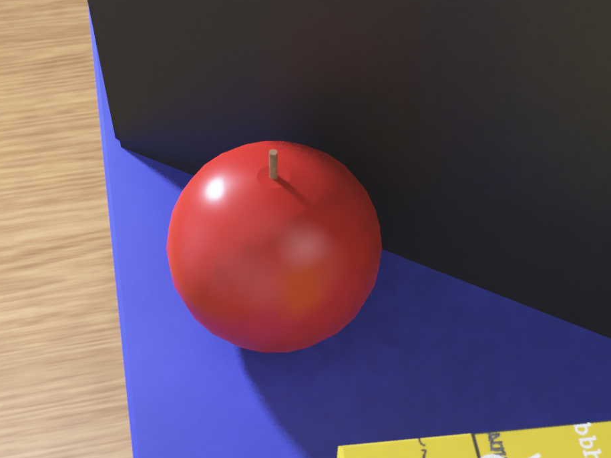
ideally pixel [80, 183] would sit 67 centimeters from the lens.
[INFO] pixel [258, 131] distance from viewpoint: 31.6 centimeters
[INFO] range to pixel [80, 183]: 136.5 centimeters
